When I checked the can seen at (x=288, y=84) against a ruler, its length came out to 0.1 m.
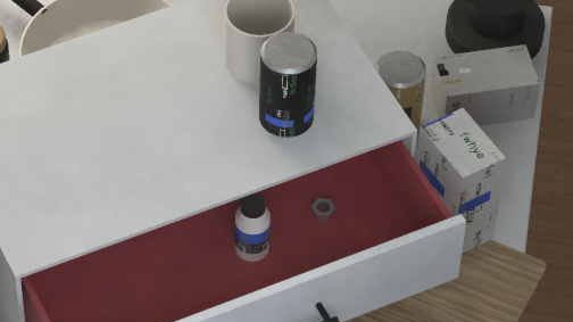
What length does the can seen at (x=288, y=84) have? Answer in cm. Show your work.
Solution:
Actual size ≈ 10.0 cm (your figure)
So the length is 10.0 cm.
